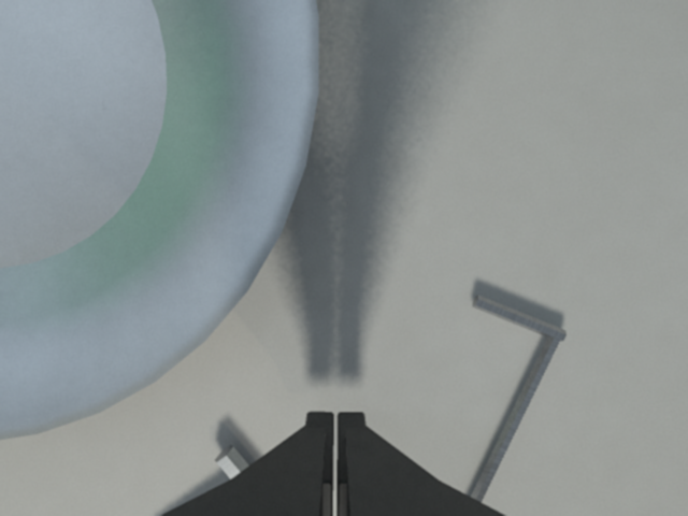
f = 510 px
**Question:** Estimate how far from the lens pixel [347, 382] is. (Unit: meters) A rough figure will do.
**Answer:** 0.14 meters

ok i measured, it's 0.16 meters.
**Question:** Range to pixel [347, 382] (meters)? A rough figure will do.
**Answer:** 0.16 meters

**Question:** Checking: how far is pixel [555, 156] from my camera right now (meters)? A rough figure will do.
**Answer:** 0.15 meters

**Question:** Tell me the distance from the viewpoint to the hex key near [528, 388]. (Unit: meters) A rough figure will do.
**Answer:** 0.16 meters

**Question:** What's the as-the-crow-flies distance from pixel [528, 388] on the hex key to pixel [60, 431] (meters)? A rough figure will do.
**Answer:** 0.15 meters

